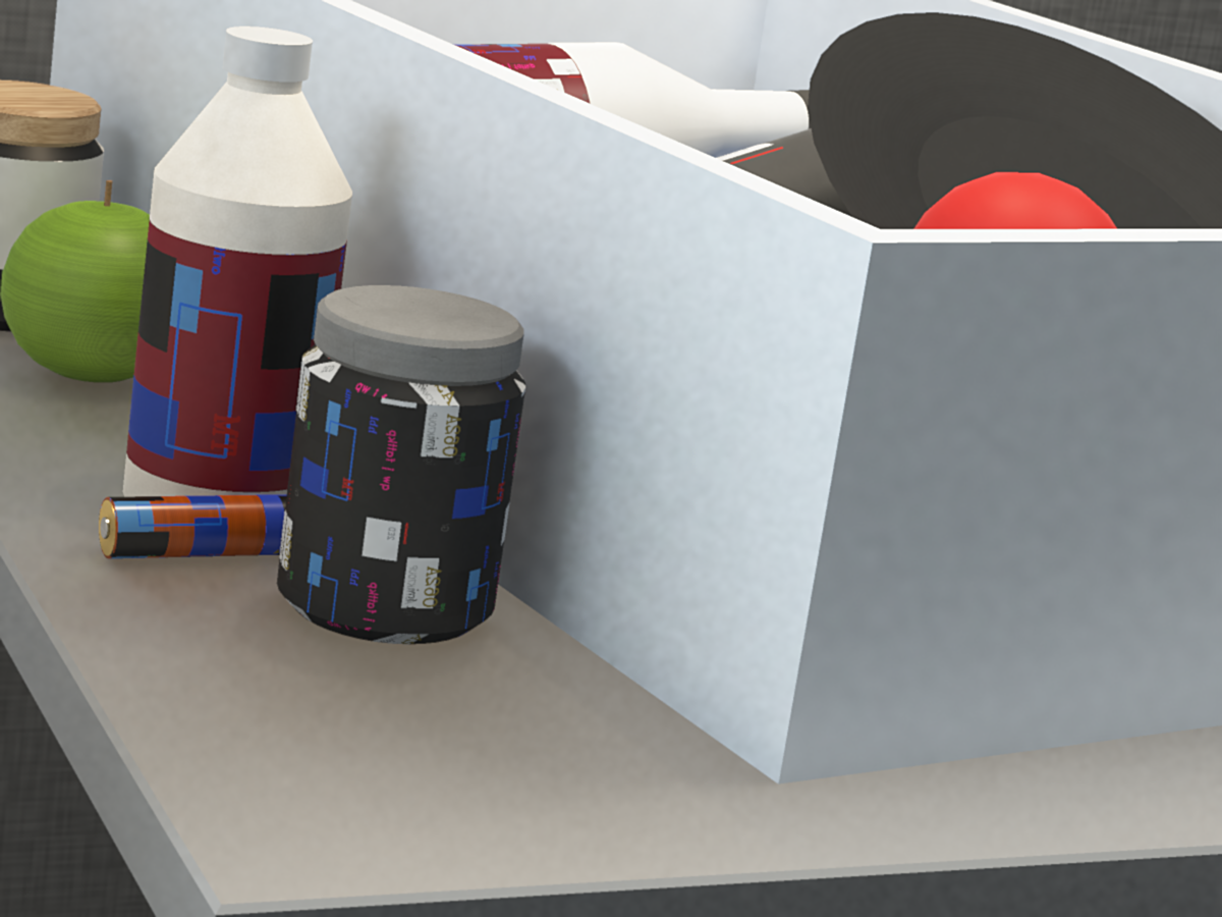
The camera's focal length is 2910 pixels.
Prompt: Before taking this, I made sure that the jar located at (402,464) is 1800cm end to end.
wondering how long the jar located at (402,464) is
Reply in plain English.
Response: I think there's been a mix-up: it looks like 11.9cm, not 1800cm.

